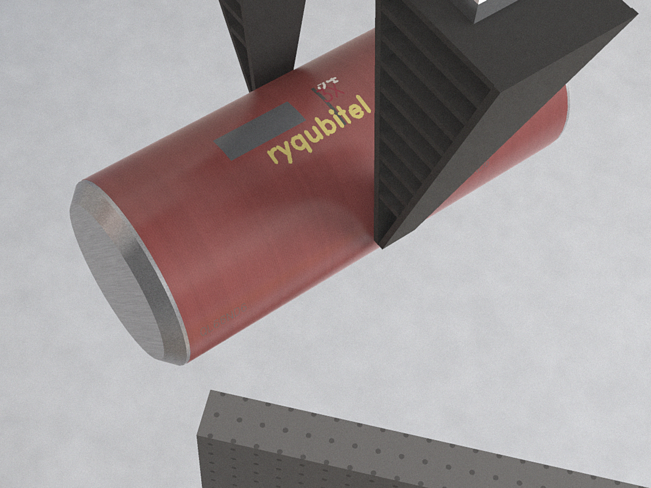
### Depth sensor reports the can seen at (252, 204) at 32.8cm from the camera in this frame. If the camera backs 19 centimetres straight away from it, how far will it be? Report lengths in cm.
51.8 centimetres

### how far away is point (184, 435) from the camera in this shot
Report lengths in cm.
~190.6 centimetres

